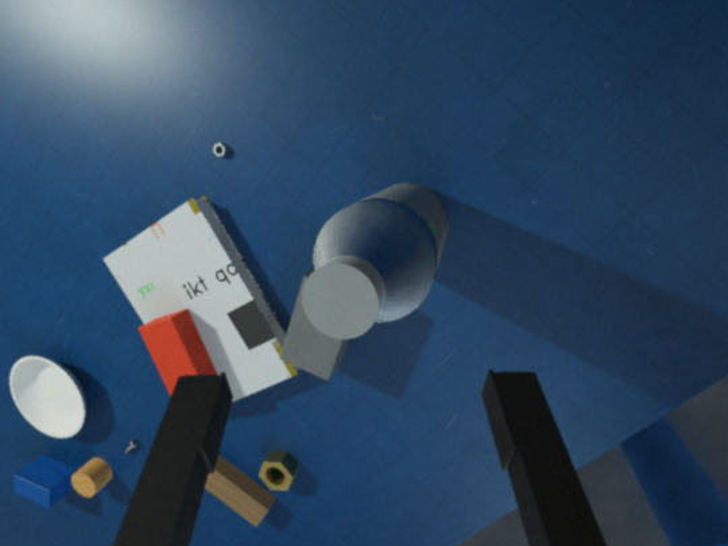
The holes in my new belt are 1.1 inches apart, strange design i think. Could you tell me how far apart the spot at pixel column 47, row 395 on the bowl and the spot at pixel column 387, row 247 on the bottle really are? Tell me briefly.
The distance is about 20 inches.
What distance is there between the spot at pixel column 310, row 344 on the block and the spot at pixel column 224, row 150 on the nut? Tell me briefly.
Around 7 inches, point to point.
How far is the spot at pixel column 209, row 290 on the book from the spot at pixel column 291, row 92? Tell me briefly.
It comes to 7 inches.
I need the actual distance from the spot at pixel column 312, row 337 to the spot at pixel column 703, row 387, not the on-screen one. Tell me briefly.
11 inches
